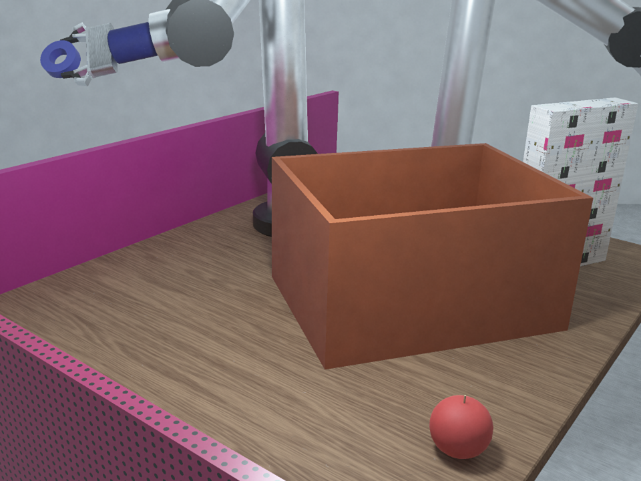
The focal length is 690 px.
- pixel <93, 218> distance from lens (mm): 1251
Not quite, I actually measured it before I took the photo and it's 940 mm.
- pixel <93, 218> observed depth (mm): 940
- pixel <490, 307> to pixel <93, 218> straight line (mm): 537
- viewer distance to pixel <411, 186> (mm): 924
